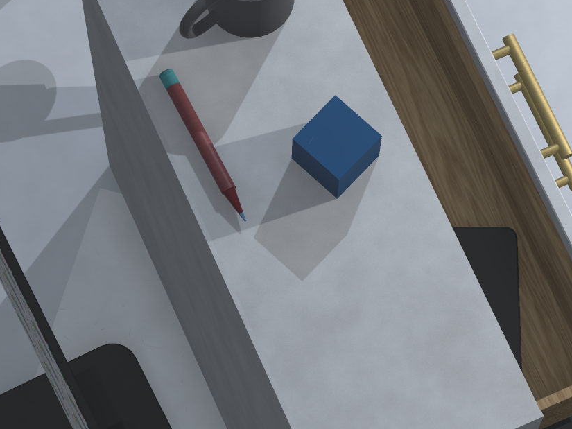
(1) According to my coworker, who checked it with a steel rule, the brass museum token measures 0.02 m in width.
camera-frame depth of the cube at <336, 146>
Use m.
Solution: around 2.07 m
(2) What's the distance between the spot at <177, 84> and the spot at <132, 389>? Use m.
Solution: around 0.58 m
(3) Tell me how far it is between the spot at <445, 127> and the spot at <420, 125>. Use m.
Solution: around 0.02 m
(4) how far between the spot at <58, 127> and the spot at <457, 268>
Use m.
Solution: around 0.74 m
